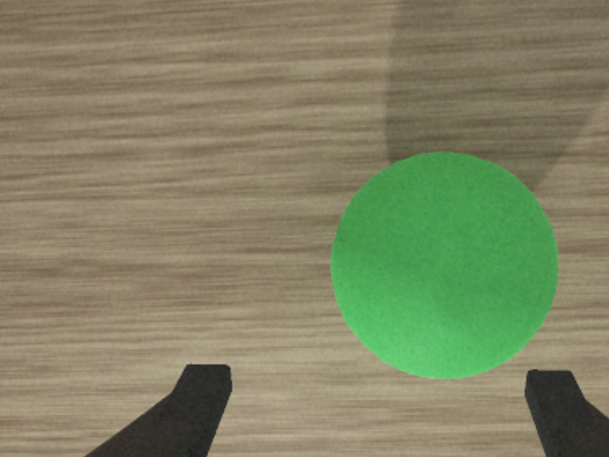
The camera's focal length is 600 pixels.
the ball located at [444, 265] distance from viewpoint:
6 inches
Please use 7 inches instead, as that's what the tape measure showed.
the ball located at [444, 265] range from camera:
7 inches
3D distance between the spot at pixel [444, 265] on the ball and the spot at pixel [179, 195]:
5 inches
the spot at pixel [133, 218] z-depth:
11 inches
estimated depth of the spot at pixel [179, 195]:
11 inches
